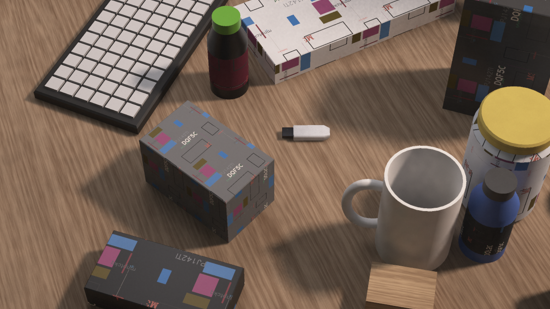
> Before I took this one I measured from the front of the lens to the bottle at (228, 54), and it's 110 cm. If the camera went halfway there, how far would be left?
55 cm
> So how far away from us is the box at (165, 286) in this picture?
97 cm
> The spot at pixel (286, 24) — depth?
118.6 cm
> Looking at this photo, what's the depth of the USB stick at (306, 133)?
111.7 cm
